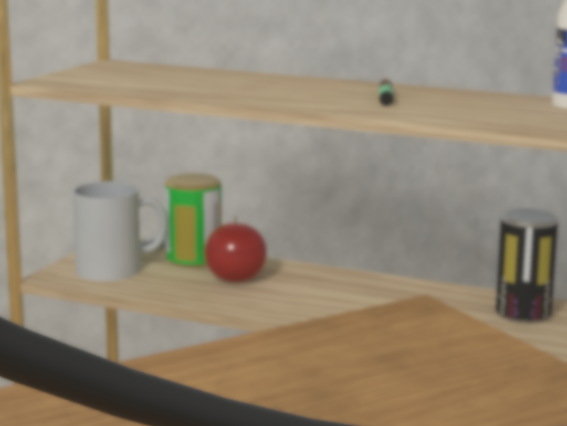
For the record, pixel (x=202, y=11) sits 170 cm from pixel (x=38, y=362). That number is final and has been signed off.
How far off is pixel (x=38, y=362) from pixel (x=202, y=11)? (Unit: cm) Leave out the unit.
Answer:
170
